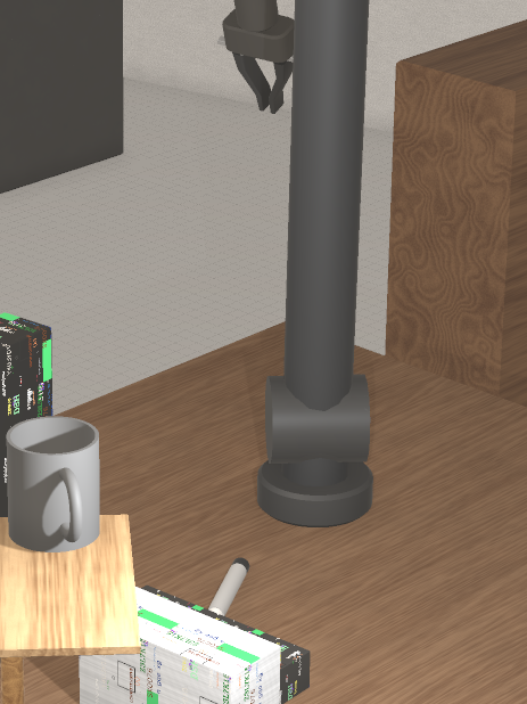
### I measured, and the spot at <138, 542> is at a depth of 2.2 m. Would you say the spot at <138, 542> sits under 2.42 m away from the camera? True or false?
True.

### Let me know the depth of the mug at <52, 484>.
Roughly 1.76 m.

